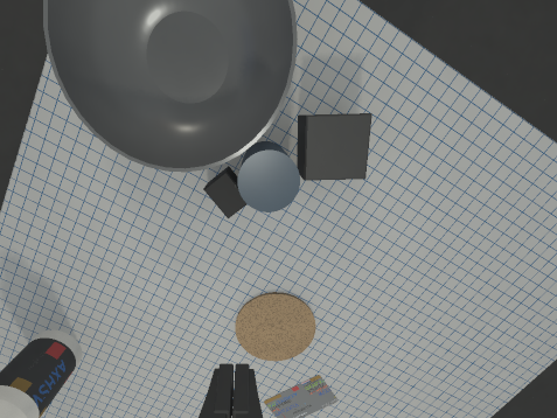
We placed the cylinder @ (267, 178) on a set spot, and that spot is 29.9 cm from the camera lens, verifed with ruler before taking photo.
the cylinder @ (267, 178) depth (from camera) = 29.9 cm.
